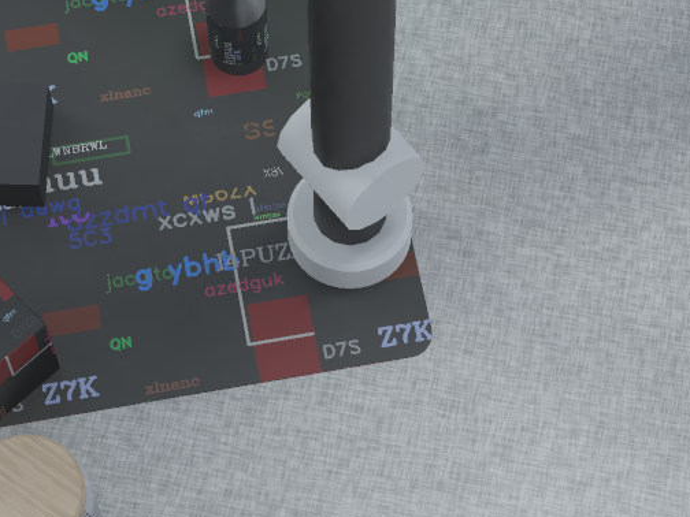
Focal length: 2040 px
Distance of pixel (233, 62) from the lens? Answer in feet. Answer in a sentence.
Pixel (233, 62) is at a depth of 4.8 ft.

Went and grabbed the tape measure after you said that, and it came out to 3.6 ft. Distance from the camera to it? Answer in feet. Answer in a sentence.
The z-distance from the camera to pixel (233, 62) is 3.6 ft.

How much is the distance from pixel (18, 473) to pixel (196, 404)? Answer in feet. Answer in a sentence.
A string stretched from pixel (18, 473) to pixel (196, 404) would measure 0.4 ft.

